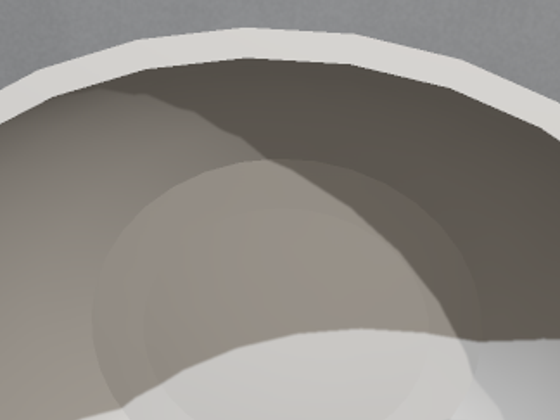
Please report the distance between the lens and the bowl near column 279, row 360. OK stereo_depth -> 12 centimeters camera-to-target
Depth: 12 centimeters.
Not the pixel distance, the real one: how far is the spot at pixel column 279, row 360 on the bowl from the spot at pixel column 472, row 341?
Straight line: 2.6 centimeters.
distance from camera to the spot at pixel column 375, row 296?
The camera is 11.5 centimeters from the spot at pixel column 375, row 296.
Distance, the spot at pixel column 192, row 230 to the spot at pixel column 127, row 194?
Straight line: 1 centimeter.
